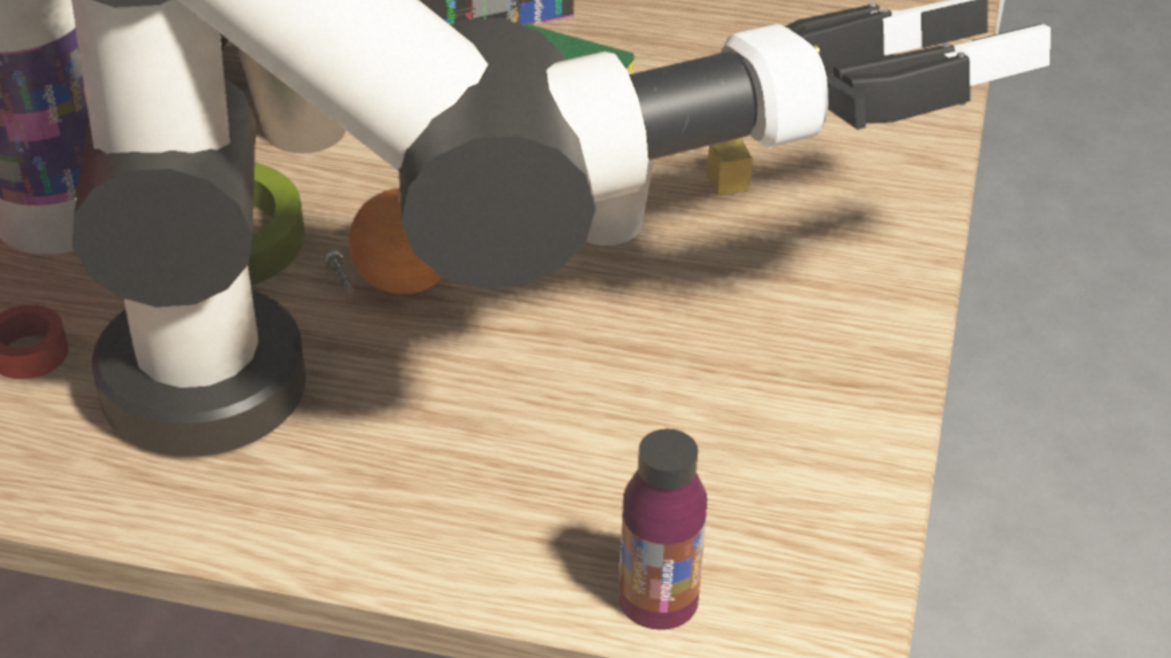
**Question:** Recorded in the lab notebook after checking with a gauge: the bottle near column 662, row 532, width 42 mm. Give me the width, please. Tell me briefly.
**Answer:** 42 mm

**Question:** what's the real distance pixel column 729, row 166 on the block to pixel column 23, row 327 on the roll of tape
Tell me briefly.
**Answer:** Straight line: 473 mm.

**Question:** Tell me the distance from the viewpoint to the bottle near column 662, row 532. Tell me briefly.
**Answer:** The depth is 950 mm.

